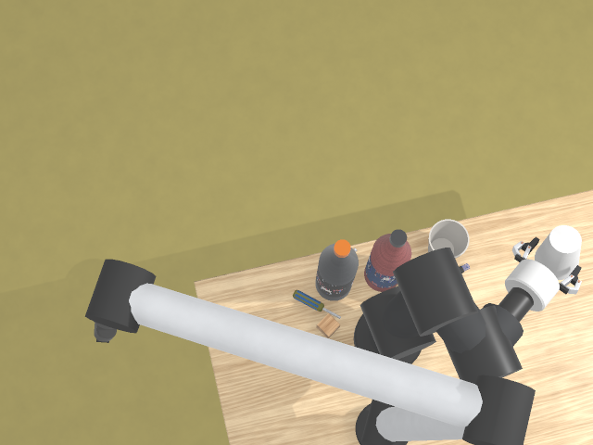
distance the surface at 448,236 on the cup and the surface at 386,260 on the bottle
~0.3 meters
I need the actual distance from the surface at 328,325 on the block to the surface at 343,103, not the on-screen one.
~1.2 meters
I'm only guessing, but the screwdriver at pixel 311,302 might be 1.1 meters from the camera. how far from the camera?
~2.1 meters
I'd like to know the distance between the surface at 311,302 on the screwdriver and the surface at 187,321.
~0.6 meters
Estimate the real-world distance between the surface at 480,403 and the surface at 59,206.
~1.9 meters
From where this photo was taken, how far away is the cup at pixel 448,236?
~2.1 meters
